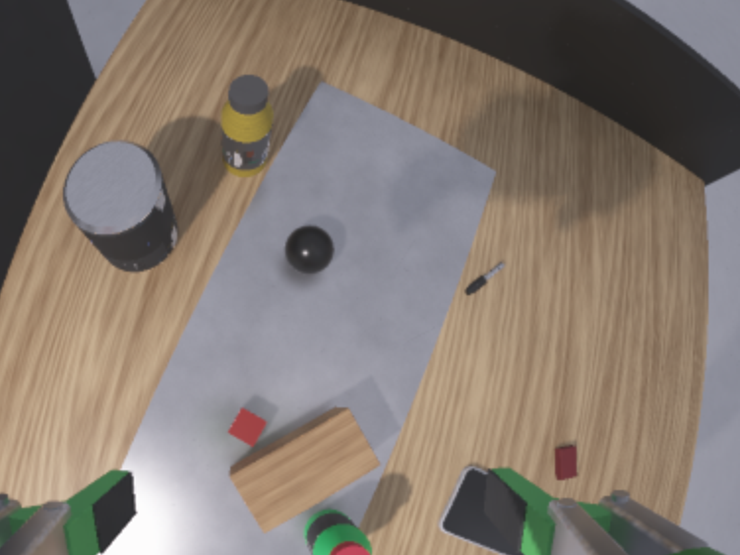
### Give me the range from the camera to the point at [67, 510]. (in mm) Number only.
81

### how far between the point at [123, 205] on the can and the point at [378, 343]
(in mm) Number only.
246

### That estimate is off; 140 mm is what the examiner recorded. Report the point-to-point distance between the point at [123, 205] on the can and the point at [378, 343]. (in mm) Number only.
140

